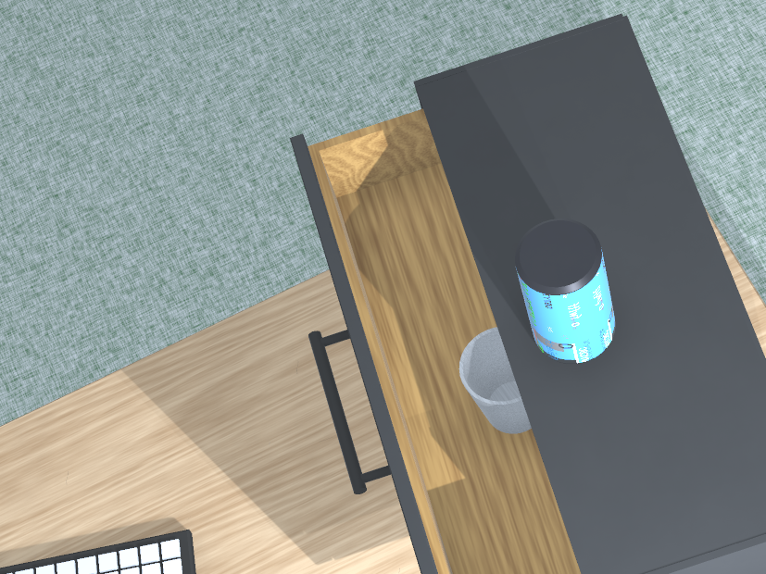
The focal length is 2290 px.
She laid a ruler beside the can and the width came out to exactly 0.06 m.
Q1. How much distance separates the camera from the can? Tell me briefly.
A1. Depth: 1.58 m.

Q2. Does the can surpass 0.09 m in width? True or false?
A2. false

